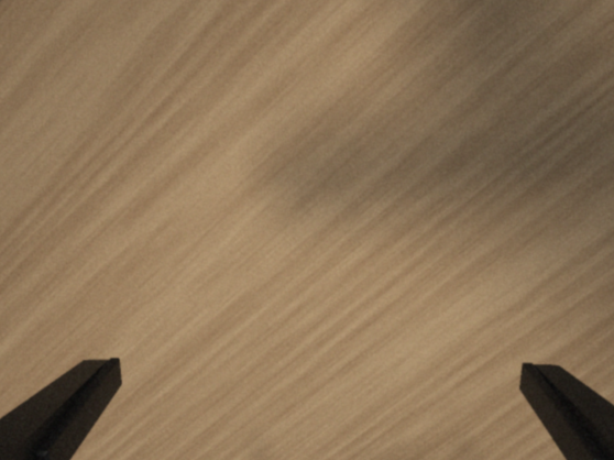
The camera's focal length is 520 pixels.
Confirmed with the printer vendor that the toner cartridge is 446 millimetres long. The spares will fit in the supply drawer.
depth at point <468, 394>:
256 millimetres.
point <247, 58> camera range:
210 millimetres.
